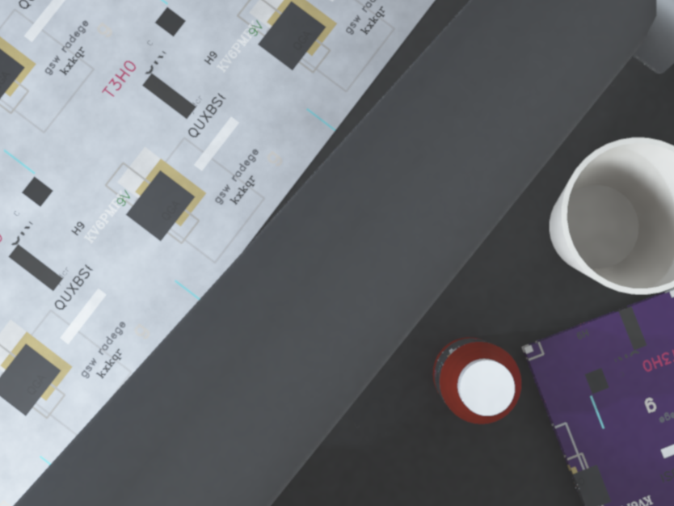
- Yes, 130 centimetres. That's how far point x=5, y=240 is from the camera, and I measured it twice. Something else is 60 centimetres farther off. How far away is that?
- 190 centimetres
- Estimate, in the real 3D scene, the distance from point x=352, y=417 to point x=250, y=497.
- about 38.2 centimetres
